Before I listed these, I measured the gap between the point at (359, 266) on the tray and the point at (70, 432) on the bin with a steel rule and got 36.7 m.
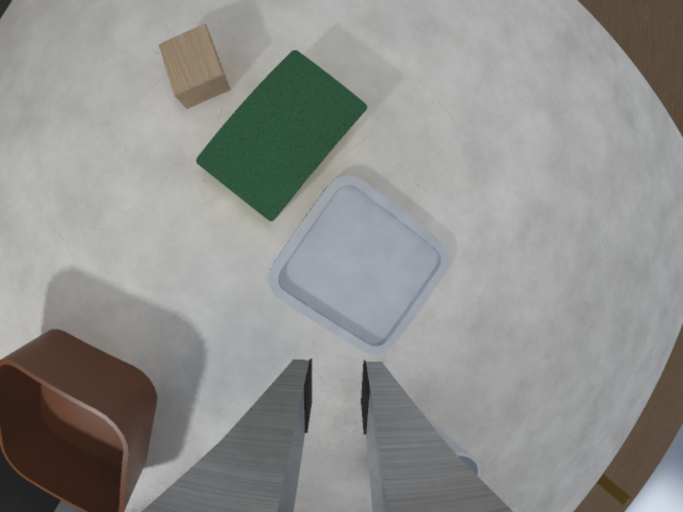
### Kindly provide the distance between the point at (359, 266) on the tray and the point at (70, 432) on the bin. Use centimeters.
About 36.7 cm, going by the photo. Is 36.7 m a typo?

